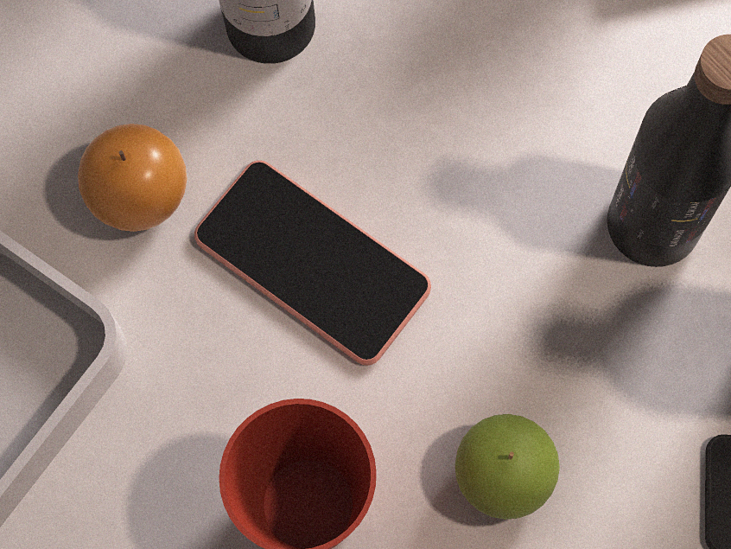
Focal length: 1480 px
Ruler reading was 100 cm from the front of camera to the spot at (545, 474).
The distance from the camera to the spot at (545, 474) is 100 cm.
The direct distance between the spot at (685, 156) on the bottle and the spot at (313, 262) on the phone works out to 30.3 cm.
